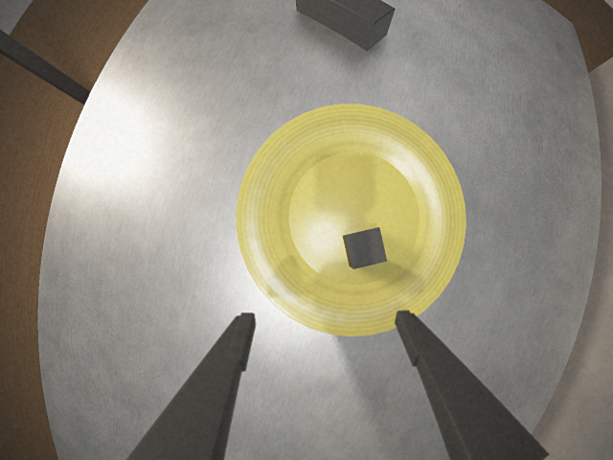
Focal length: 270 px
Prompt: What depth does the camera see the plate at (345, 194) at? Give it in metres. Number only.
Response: 0.234

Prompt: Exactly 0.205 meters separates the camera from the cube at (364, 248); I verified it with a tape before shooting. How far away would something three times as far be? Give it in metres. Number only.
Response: 0.615

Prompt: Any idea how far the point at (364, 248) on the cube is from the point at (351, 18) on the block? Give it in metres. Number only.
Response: 0.224

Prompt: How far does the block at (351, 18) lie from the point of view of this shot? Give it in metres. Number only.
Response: 0.211

